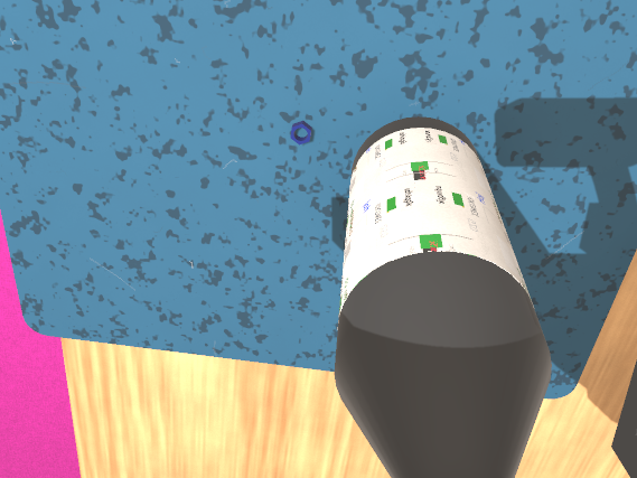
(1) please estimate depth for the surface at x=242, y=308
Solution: I'd say 35.7 cm.
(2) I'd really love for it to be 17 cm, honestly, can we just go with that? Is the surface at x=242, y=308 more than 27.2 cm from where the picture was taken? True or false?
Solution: True.
